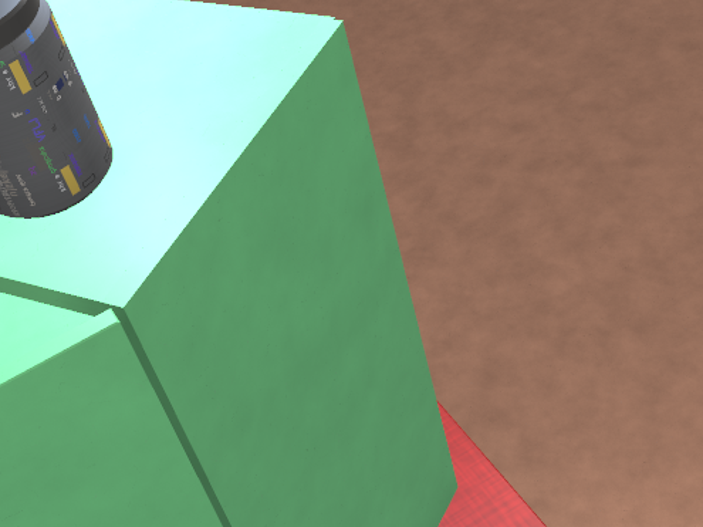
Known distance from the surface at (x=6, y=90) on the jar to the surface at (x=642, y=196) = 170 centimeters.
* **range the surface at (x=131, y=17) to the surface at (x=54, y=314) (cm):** 21.9
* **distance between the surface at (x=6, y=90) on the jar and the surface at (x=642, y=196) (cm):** 170
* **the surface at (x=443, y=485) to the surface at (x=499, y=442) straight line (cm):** 80.2
